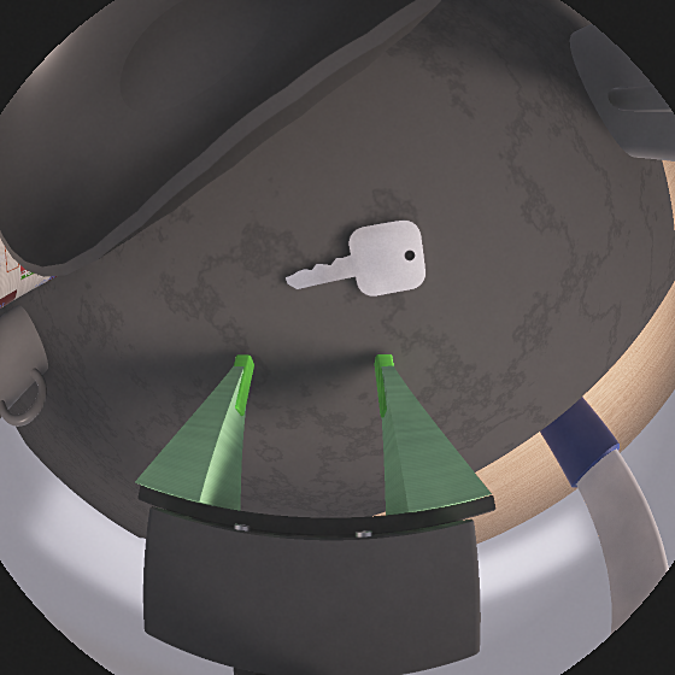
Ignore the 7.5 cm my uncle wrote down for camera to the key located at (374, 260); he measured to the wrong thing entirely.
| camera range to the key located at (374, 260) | 8.6 cm. |
